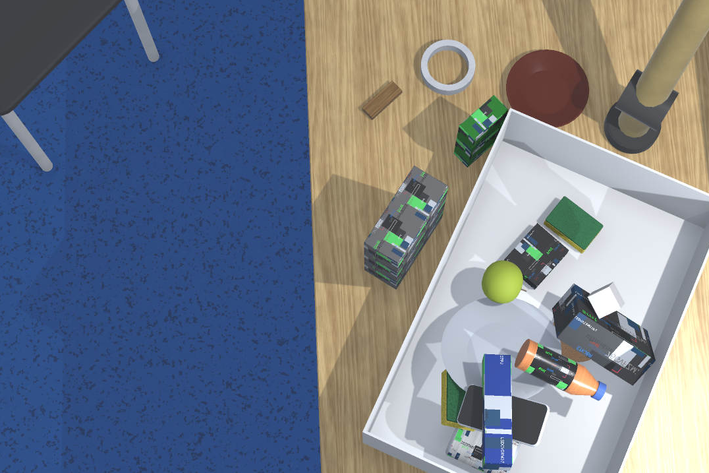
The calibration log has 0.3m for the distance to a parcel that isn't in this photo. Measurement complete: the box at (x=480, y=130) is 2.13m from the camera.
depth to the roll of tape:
2.3m
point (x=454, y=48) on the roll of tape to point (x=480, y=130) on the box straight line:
0.23m
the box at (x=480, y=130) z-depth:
2.13m
